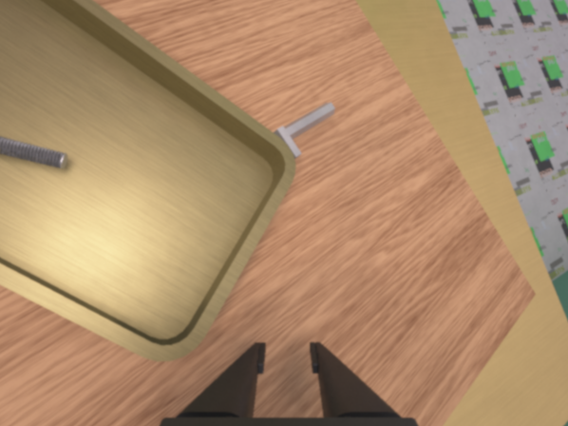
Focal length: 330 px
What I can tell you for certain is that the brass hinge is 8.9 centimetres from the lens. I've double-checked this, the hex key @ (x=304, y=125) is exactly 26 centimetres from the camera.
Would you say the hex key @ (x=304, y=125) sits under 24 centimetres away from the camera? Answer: nope
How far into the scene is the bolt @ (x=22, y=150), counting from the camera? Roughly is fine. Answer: 18 centimetres
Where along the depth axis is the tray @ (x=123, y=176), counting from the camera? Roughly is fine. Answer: 21 centimetres
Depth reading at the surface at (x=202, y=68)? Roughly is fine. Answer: 25 centimetres
